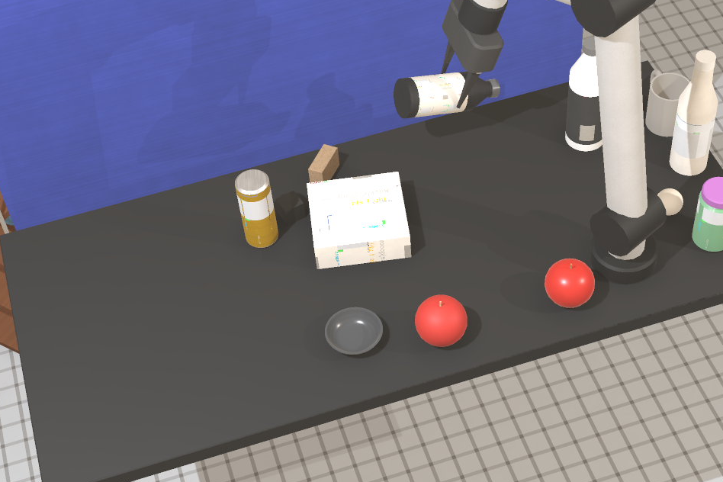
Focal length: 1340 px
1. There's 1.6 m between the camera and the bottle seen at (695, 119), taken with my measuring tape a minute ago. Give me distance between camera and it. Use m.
It's 1.6 m.
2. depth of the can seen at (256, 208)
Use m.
1.59 m from the camera.
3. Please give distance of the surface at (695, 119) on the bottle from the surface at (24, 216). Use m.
I get 0.98 m.
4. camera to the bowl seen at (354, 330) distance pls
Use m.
Depth: 1.55 m.
